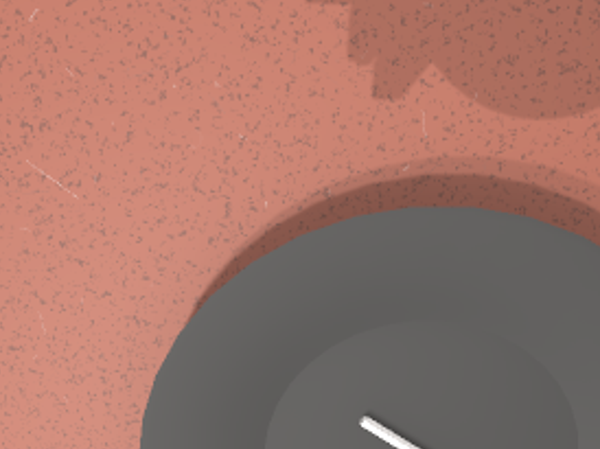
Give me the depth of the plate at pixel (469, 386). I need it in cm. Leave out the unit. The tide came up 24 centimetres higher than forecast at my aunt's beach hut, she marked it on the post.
23.2
